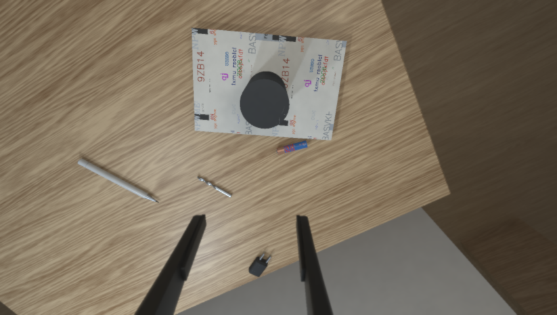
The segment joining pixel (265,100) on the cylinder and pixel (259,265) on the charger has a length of 30.4 cm.
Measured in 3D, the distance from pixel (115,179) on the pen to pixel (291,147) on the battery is 26.6 cm.
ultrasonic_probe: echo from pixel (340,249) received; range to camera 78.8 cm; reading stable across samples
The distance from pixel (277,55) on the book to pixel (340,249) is 60.1 cm.
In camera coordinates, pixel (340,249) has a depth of 78.8 cm.
